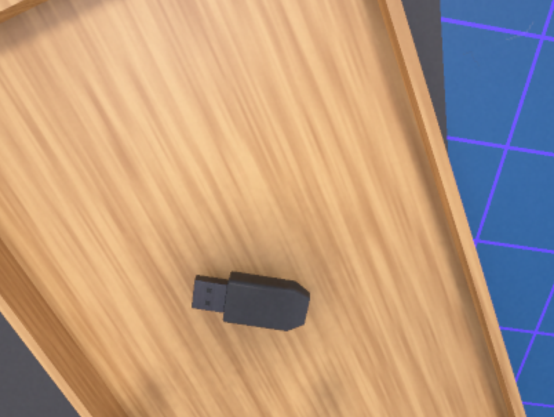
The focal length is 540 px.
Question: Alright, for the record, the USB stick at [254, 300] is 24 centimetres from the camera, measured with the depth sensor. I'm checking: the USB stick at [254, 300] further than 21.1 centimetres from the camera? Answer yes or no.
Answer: yes

